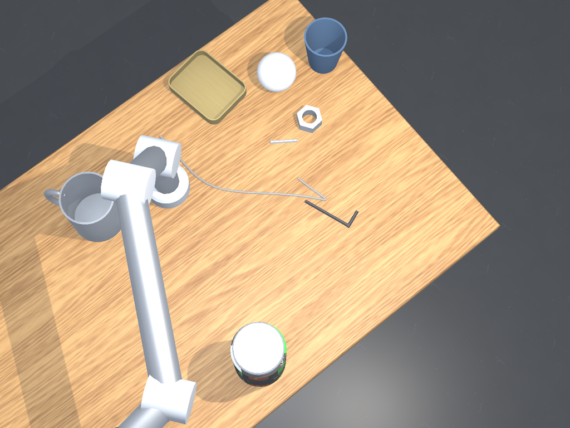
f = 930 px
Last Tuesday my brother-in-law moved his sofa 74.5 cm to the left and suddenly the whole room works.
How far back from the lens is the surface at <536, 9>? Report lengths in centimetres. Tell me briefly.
The surface at <536, 9> is at a depth of 243 centimeters.

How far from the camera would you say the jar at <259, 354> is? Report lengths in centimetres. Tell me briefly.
The jar at <259, 354> has a depth from the camera of 132 centimeters.

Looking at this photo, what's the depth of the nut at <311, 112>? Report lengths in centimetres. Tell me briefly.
The z-distance from the camera to the nut at <311, 112> is 157 centimeters.

